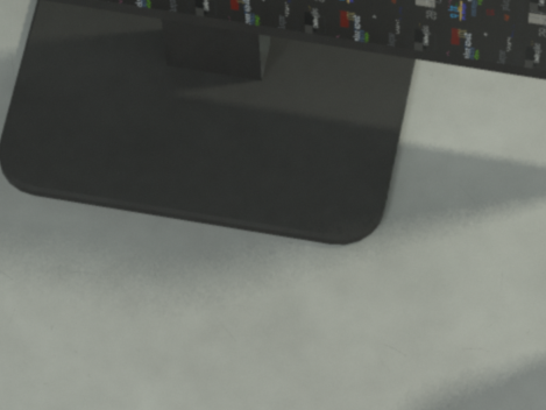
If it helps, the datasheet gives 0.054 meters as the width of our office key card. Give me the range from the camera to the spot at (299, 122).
The distance between the lens and the spot at (299, 122) is 1.83 meters.
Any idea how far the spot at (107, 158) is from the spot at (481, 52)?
From the spot at (107, 158) to the spot at (481, 52) it is 0.23 meters.
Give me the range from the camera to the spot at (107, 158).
Along the camera's viewing axis, the spot at (107, 158) is 1.83 meters out.
